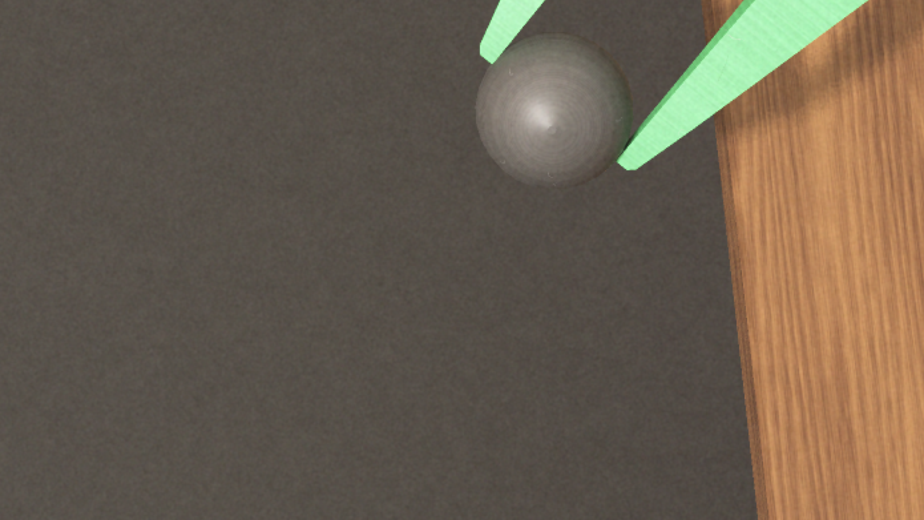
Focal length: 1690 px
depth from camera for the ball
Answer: Around 40.6 cm.
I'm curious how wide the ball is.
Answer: It's about 3.8 cm across.
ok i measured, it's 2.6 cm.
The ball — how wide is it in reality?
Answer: No need to estimate: it's 2.6 cm.
